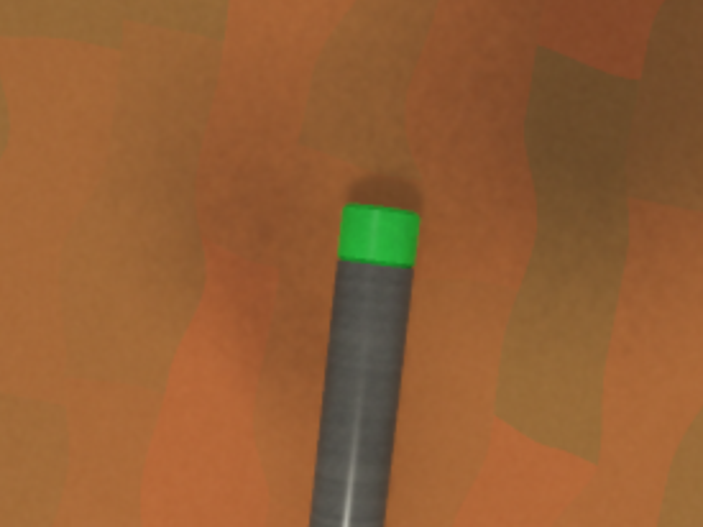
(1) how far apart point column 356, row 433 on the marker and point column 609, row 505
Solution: Between point column 356, row 433 on the marker and point column 609, row 505, the distance is 67 millimeters.
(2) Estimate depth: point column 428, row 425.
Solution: The camera is separated from point column 428, row 425 by 230 millimeters.
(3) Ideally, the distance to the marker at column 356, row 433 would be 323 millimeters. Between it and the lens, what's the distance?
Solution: Seen from the camera, the marker at column 356, row 433 lies at a depth of 213 millimeters.
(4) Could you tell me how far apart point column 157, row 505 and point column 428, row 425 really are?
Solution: The distance from point column 157, row 505 to point column 428, row 425 is 71 millimeters.
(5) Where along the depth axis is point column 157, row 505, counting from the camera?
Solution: The depth of point column 157, row 505 is 237 millimeters.
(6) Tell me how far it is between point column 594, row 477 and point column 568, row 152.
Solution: A straight line from point column 594, row 477 to point column 568, row 152 would be 79 millimeters long.
